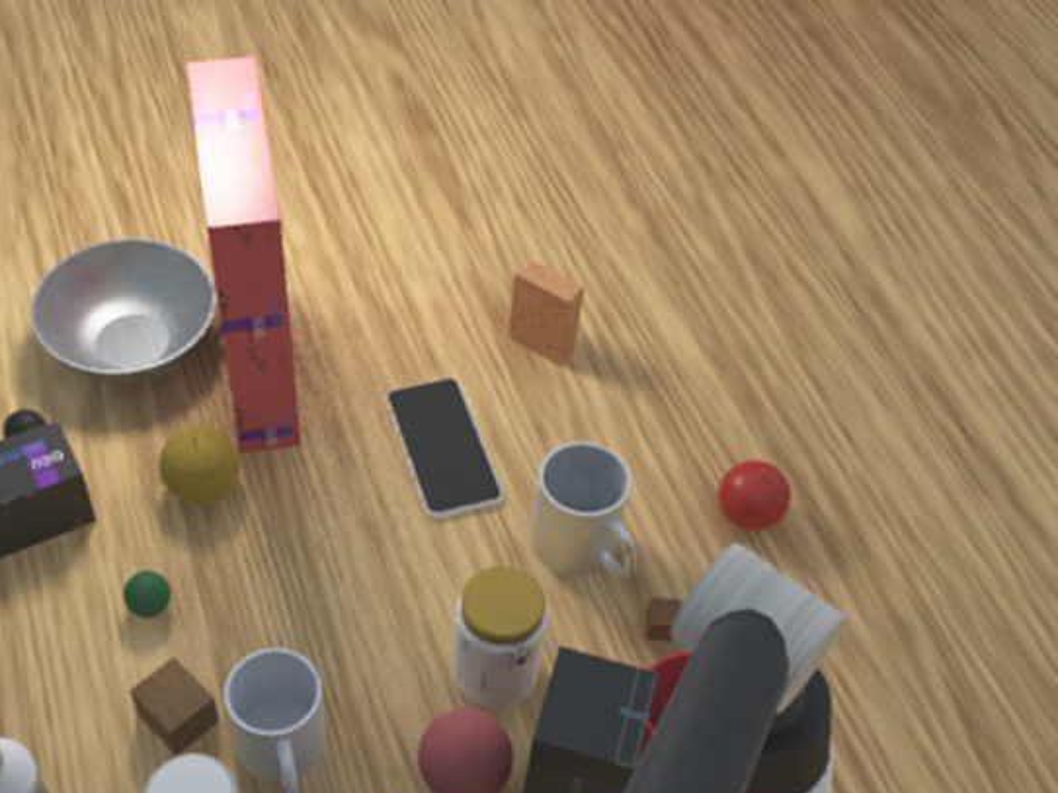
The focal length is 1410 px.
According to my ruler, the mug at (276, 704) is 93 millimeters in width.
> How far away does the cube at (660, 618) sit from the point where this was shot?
1593 millimeters
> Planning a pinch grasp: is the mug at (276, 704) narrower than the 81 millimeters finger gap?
no
